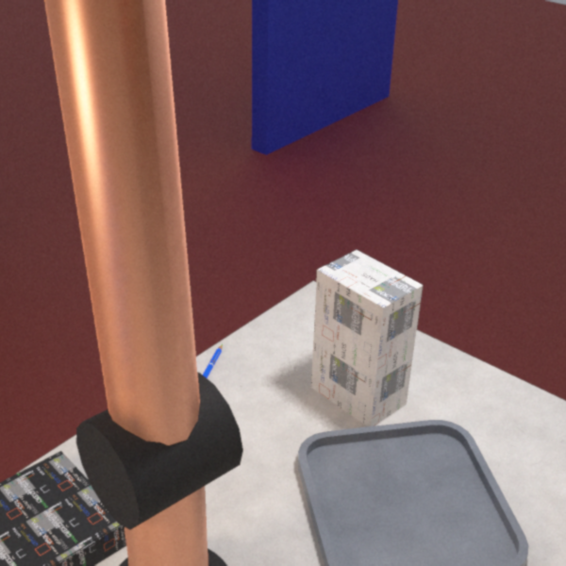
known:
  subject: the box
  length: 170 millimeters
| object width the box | 105 millimeters |
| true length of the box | 170 millimeters |
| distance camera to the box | 868 millimeters |
